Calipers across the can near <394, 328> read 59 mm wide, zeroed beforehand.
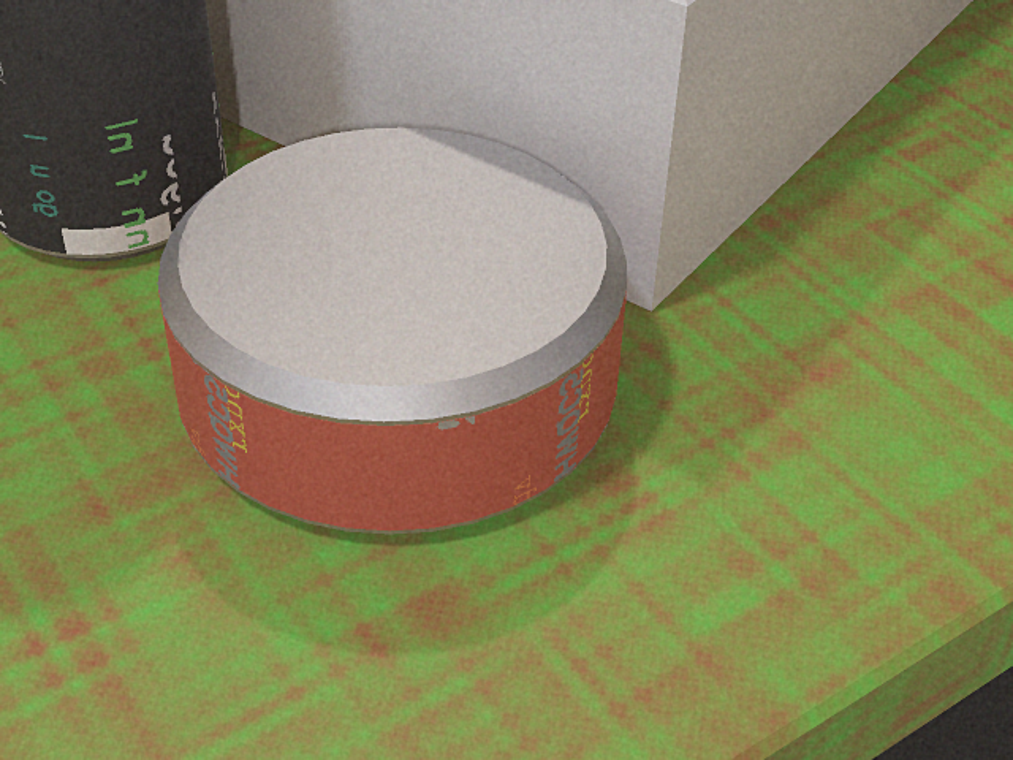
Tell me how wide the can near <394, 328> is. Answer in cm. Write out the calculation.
Physical size ≈ 5.9 cm (given)
So the width is 5.9 cm.
